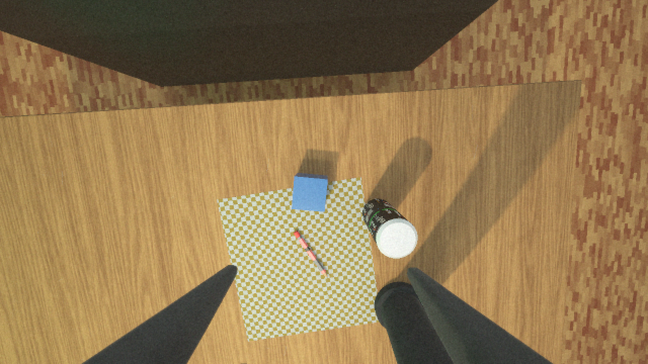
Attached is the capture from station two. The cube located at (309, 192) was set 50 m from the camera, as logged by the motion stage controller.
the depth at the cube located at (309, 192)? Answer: I think there's been a mix-up: it looks like 0.414 m, not 50 m.
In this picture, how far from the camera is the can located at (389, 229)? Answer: approximately 0.337 m
